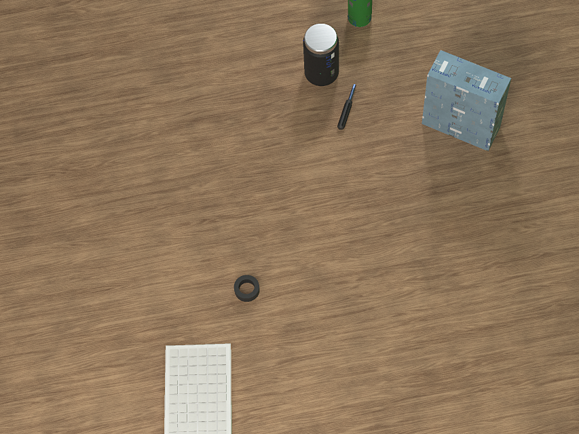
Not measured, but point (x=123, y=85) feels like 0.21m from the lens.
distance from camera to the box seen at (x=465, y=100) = 2.72m
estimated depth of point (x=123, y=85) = 2.96m
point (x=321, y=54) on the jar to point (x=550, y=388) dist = 0.83m
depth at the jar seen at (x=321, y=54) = 2.82m
